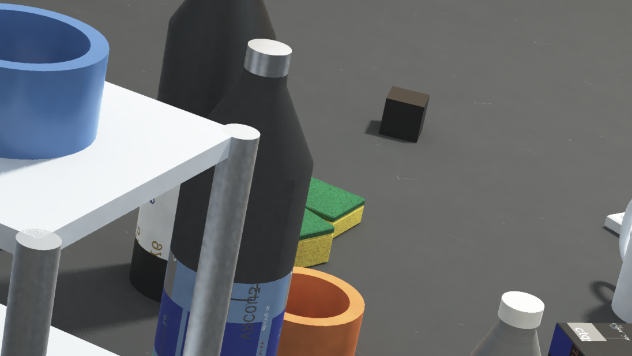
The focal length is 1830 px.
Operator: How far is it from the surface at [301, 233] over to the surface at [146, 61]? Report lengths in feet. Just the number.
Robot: 1.6
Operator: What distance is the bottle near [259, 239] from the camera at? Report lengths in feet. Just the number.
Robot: 4
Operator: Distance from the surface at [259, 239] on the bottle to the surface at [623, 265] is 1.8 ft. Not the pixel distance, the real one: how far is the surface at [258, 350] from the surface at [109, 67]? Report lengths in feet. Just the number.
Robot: 2.7
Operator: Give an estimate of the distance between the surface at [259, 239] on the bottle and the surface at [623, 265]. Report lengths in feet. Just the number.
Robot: 1.8
